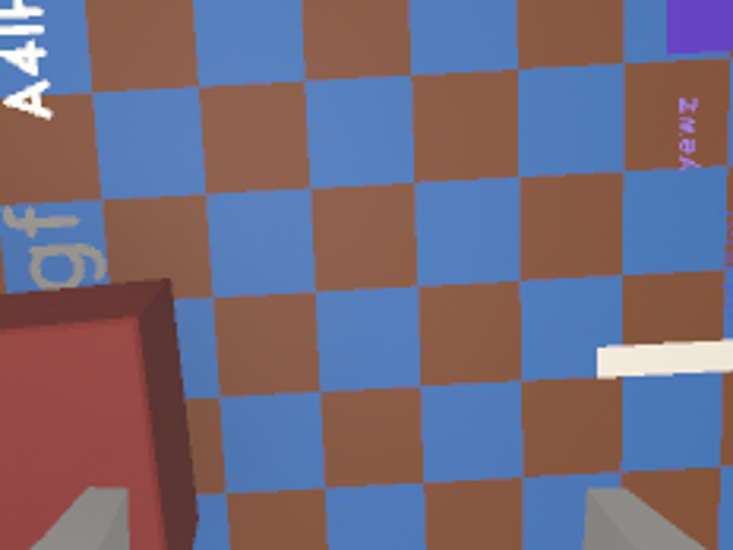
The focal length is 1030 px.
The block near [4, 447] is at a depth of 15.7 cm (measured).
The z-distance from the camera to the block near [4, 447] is 15.7 cm.
